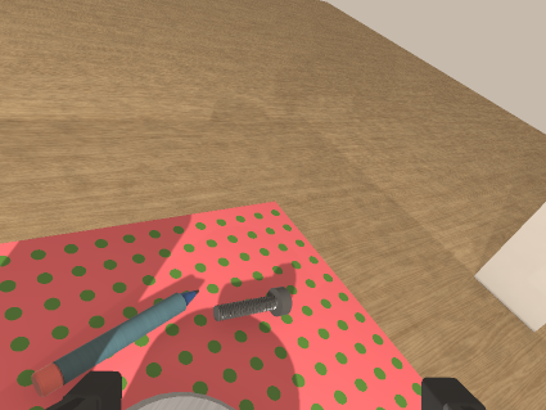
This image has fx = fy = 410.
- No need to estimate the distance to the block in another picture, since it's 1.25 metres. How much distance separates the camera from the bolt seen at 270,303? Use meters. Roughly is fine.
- 0.27 metres
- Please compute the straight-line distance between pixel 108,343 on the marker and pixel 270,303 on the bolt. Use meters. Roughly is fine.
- 0.1 metres
